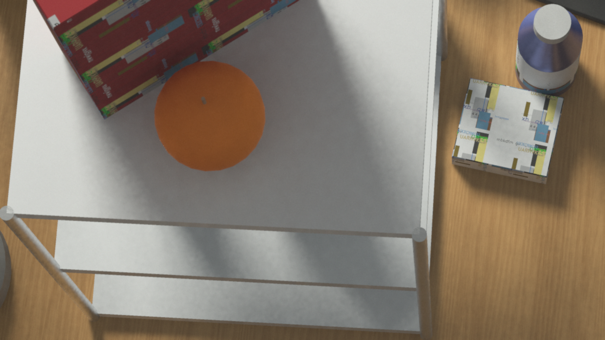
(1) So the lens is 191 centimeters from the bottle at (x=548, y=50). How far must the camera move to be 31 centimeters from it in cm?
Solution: 160 centimeters
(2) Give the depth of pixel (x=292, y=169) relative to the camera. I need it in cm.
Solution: 160 centimeters
